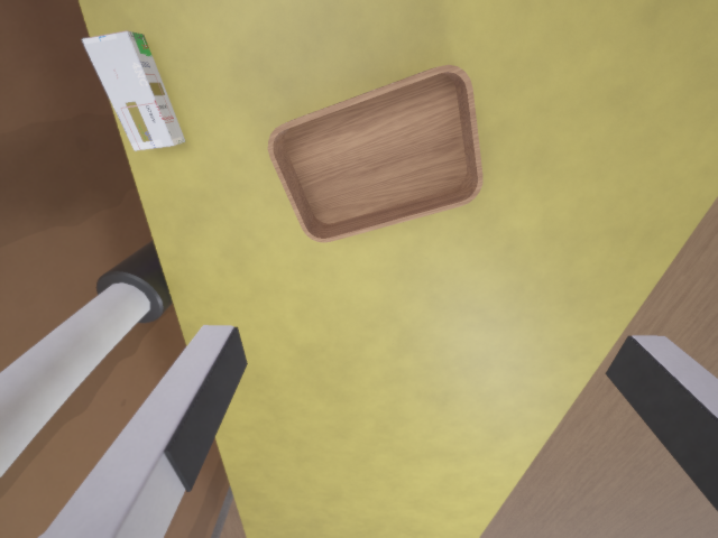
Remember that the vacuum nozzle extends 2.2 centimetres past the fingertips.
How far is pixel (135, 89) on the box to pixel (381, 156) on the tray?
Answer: 24.1 centimetres
